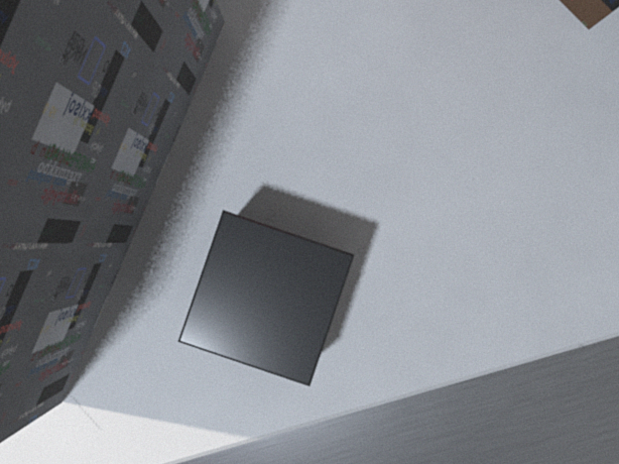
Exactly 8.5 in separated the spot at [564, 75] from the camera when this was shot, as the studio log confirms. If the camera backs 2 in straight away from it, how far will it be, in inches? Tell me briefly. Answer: That would be 10.5 in.
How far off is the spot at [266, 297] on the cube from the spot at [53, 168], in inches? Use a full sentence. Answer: Taking depth into account, the spot at [266, 297] on the cube and the spot at [53, 168] are 2.6 in apart.
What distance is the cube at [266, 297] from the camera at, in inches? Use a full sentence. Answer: Measured from the camera, the cube at [266, 297] is 7.1 in away.
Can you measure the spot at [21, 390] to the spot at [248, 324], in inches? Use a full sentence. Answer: The 3D distance between the spot at [21, 390] and the spot at [248, 324] comes to 2.2 in.
